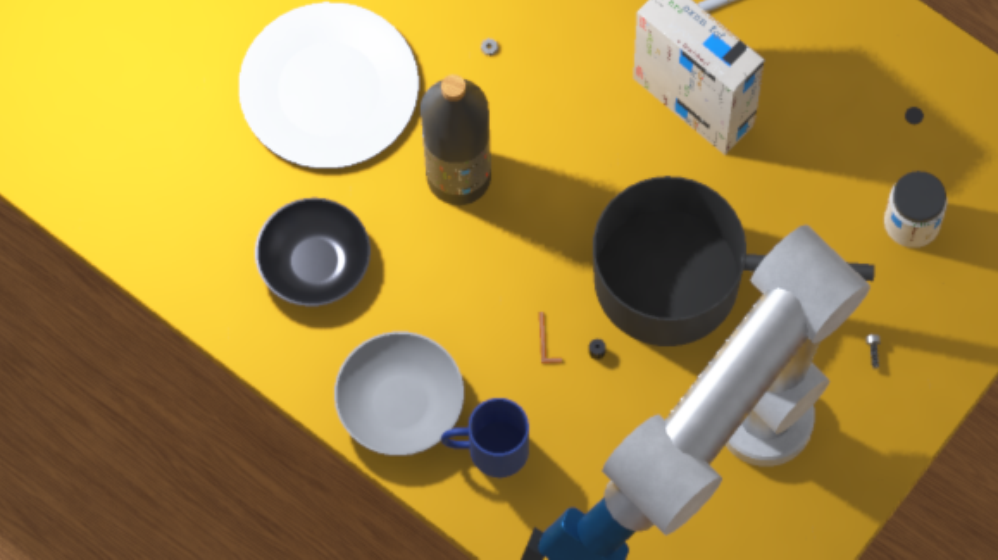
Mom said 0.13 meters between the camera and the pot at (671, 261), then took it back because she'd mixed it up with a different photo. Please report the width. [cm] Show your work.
Depth ≈ 446.4 cm
Endpoints: (601, 217), (733, 302)
Apparent span = √((733 - 601)² + (302 - 217)²) = 157 px
Focal length ≈ 3420 px
Physical span = depth · apparent span / focal length = 446.4 · 157 / 3420 = 20.5 cm
